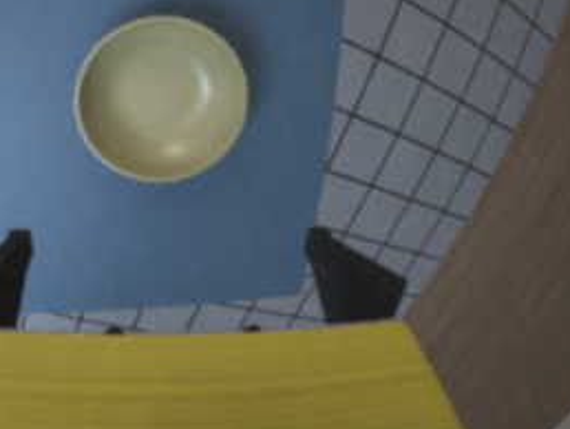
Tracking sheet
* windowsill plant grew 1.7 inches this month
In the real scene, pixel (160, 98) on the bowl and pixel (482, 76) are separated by 13.2 inches, point to point.
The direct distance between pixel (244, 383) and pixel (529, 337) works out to 107.8 inches.
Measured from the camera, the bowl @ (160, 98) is 14.1 inches away.
